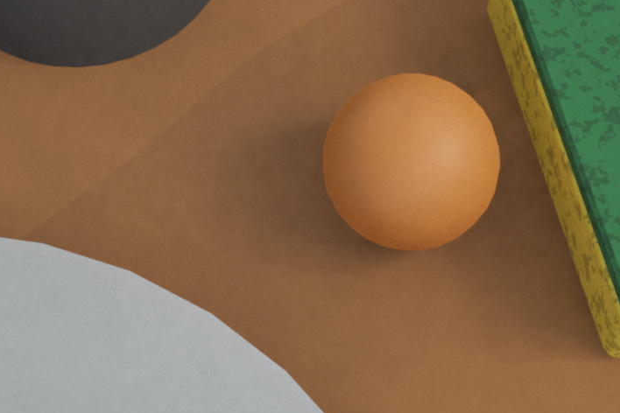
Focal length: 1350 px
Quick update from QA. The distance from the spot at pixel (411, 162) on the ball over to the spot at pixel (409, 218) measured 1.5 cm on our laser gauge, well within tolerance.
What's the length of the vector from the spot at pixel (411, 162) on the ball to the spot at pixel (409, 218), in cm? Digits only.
1.5
